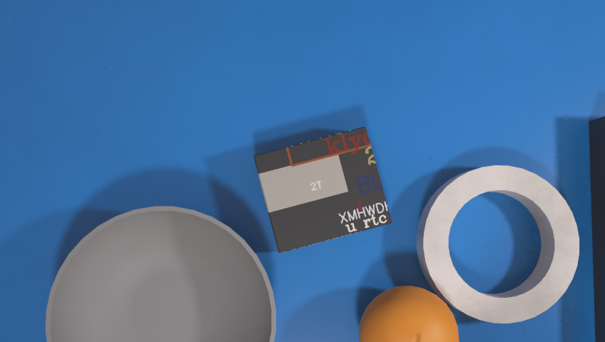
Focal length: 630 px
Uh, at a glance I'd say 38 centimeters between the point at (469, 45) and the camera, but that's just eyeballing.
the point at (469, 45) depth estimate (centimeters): 48
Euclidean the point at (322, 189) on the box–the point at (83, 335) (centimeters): 19
